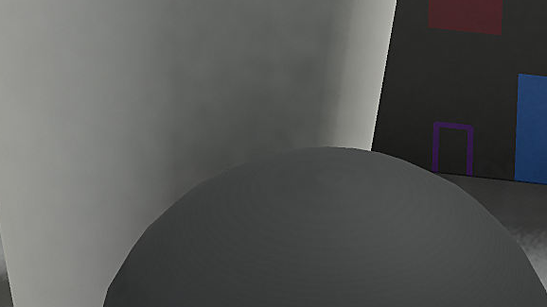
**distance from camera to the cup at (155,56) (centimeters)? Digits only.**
63.6

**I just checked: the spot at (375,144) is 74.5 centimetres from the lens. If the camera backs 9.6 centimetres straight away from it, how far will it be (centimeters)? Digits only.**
84.1

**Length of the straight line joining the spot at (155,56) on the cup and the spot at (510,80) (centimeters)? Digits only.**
11.2

